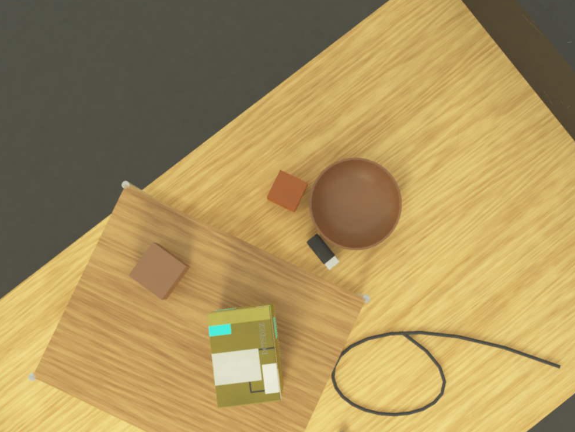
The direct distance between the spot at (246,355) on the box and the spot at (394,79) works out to 531 millimetres.
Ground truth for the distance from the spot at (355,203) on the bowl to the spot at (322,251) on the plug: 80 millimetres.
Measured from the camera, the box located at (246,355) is 1075 millimetres away.
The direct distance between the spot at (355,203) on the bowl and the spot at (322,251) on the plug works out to 80 millimetres.
